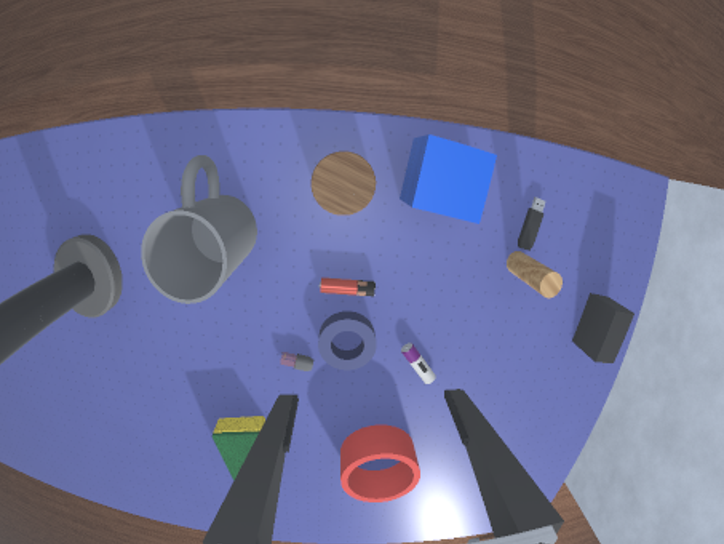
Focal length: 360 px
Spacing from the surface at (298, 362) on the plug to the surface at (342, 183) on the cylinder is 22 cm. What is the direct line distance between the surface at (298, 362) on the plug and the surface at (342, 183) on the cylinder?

22 cm.

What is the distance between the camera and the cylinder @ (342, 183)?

33.5 cm.

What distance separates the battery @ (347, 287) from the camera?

39.6 cm.

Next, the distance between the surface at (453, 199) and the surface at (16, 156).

57.4 cm.

